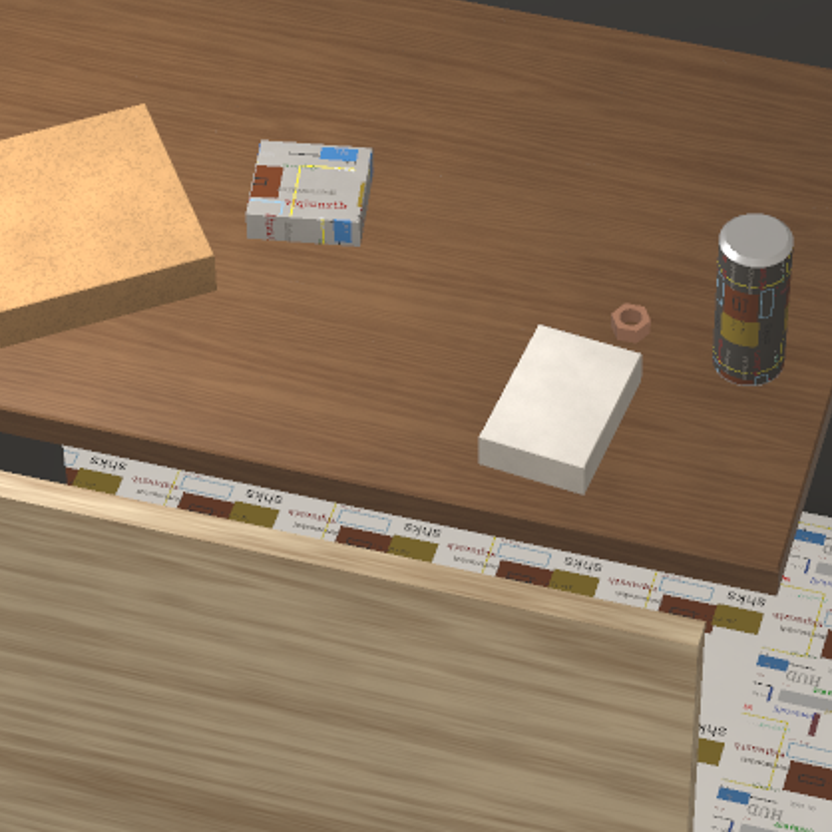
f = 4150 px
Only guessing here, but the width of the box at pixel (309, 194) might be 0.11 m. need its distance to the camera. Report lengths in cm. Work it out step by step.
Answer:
Physical size: about 8.9 cm
Edge pixels: (251, 189), (368, 197)
Apparent size = sqrt((368 - 251)^2 + (197 - 189)^2) = 117 px
Distance from the camera = focal length * physical size / apparent size = 4150 * 8.9 / 117 = 315.7 cm
